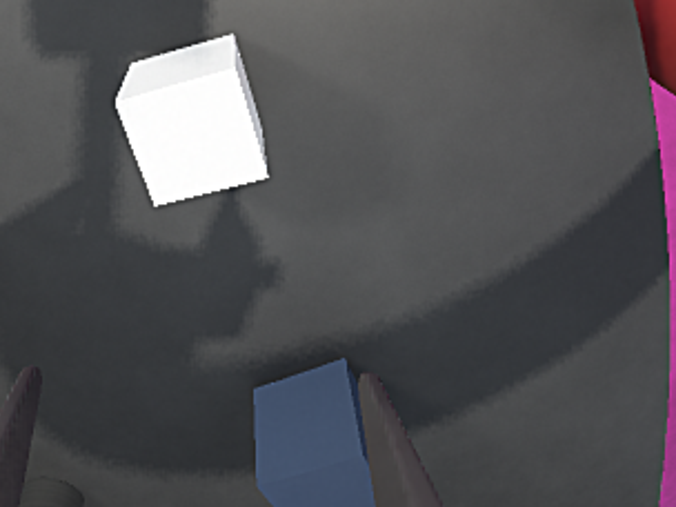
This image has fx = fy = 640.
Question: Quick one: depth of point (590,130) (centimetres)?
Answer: 29.1 cm

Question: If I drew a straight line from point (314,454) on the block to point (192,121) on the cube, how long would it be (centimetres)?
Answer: 17.5 cm

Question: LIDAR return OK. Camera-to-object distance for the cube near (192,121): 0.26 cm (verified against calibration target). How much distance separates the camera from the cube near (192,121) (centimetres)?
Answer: I think there's been a mix-up: it looks like 21.3 cm, not 0.26 cm.

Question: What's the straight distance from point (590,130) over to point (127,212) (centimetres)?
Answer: 22.1 cm

